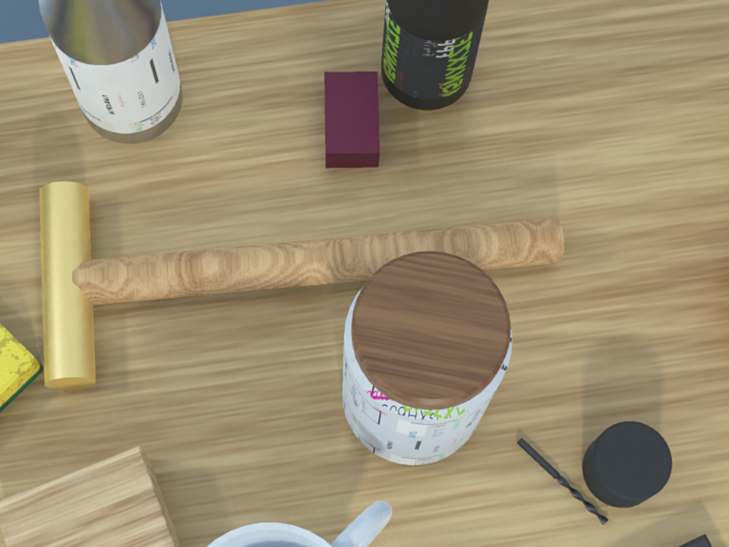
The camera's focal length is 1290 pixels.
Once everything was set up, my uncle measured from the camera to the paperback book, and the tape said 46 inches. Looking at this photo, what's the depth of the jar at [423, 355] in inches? around 21.8 inches
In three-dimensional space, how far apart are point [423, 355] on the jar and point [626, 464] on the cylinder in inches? around 6.3 inches
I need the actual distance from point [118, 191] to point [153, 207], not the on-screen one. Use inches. around 0.9 inches
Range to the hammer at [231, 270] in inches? around 27.1 inches
